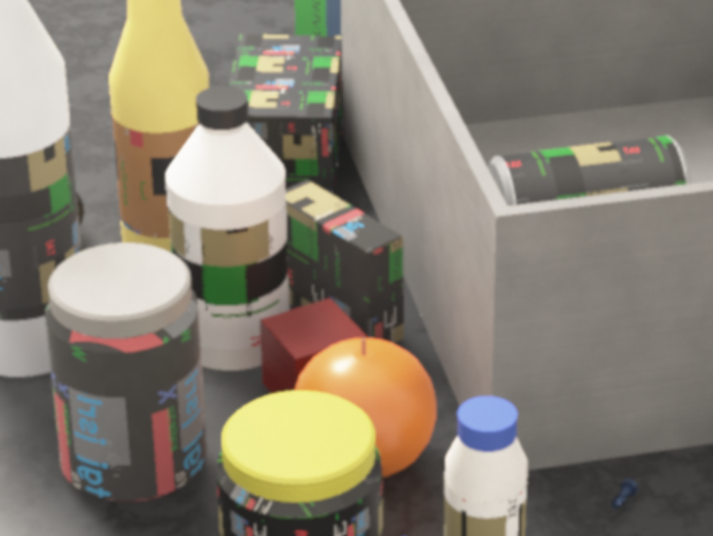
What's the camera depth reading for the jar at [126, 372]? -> Approximately 119.7 cm.
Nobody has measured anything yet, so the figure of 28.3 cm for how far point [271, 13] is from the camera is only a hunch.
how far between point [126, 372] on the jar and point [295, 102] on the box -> Somewhere around 36 cm.
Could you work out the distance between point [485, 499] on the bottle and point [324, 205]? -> ~28.6 cm
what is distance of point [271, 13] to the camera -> Depth: 176.3 cm.
